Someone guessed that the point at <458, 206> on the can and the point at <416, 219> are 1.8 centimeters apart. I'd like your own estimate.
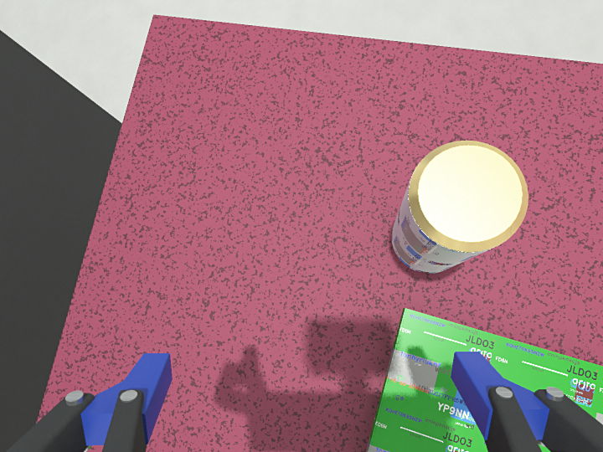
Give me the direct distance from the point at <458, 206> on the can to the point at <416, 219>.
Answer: 1.9 centimeters.
